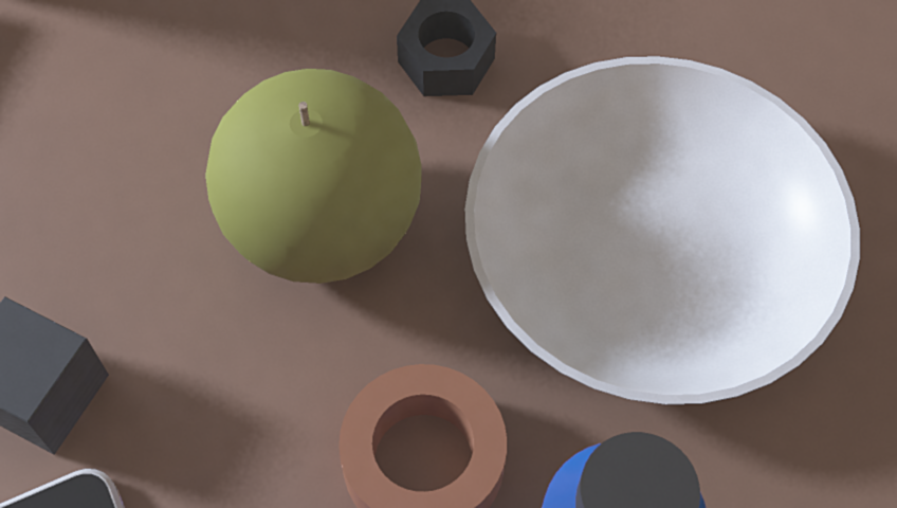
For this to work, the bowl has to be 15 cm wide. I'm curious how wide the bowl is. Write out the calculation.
Distance ~ 43.8 cm
Edges: (467, 230), (858, 230)
Size in the image = 858 - 467 = 391 px
Focal length ~ 1320 px
Physical size = distance * size in the image / focal length = 43.8 * 391 / 1320 = 13.0 cm
